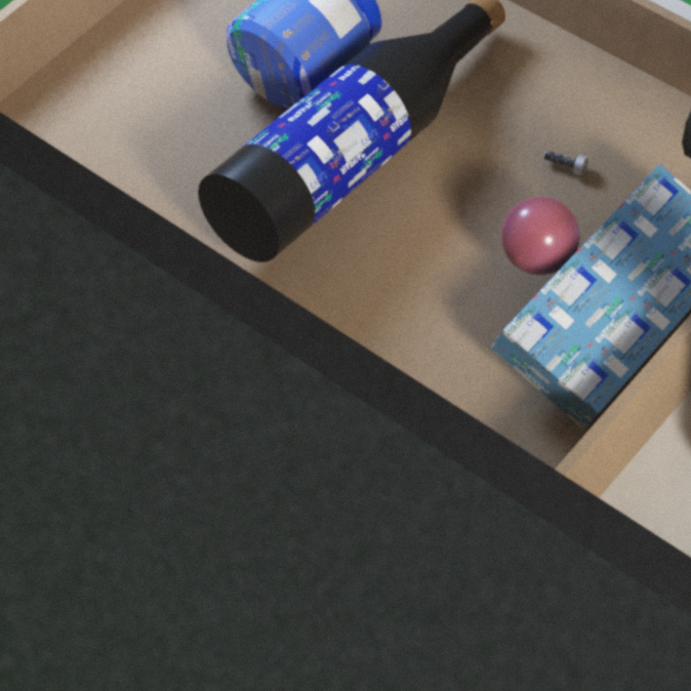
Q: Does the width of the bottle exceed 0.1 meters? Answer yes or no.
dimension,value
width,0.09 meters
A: No.
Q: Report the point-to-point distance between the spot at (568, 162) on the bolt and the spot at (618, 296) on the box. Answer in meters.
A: About 0.2 meters.
